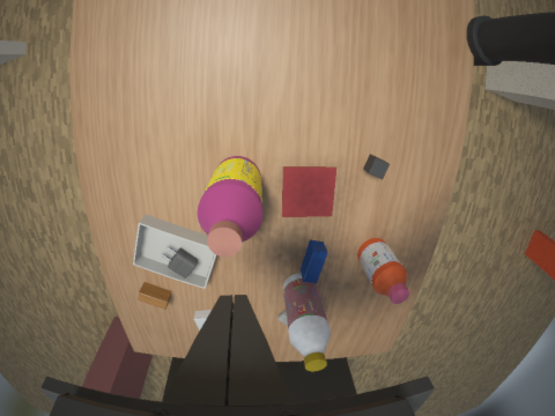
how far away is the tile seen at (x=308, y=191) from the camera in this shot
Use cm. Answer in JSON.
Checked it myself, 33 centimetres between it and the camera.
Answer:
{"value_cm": 33}
